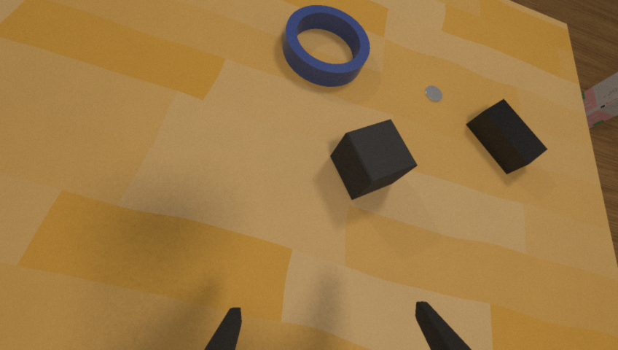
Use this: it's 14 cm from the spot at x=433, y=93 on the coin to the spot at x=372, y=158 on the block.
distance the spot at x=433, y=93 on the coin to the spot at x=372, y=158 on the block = 14 cm
